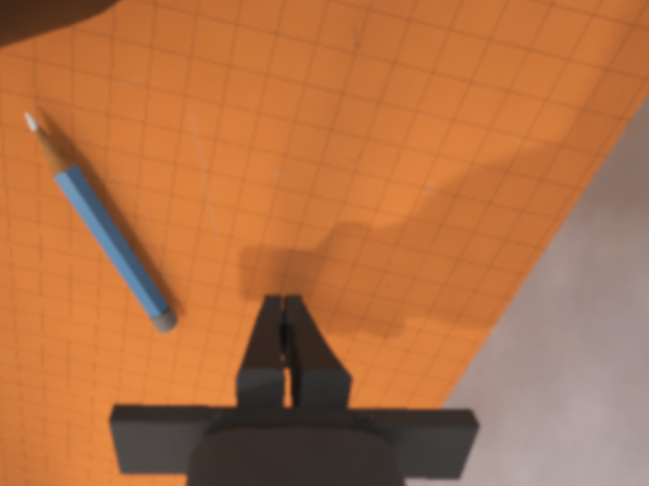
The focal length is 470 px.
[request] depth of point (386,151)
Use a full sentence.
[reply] The depth of point (386,151) is 14.3cm.
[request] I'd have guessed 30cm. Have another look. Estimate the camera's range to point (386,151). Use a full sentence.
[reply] The distance between the lens and point (386,151) is 14.3cm.
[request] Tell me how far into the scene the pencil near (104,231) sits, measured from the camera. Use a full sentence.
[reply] The pencil near (104,231) is at a depth of 14cm.
